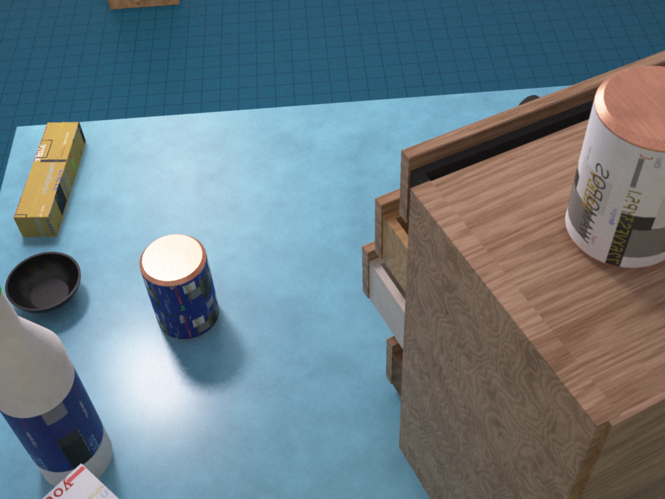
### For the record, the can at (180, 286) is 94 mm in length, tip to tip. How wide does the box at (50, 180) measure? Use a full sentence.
The physical width of the box at (50, 180) comes out to 43 mm.

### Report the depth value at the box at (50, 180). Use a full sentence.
The depth of the box at (50, 180) is 842 mm.

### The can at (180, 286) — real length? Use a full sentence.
The span of the can at (180, 286) along its longest direction is 94 mm.

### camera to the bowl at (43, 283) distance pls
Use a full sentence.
The depth of the bowl at (43, 283) is 792 mm.

